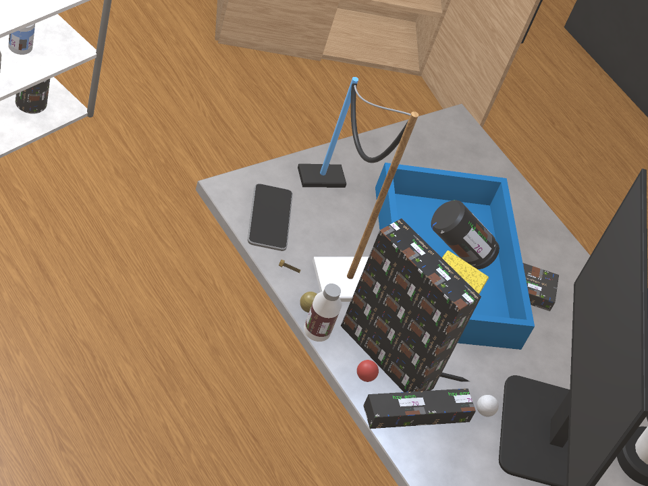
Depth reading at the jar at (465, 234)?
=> 2.66 m
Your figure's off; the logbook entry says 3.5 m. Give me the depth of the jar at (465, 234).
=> 3.5 m
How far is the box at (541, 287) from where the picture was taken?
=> 3.59 m
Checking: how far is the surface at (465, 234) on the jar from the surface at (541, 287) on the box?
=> 0.26 m
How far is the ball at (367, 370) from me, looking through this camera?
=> 3.27 m
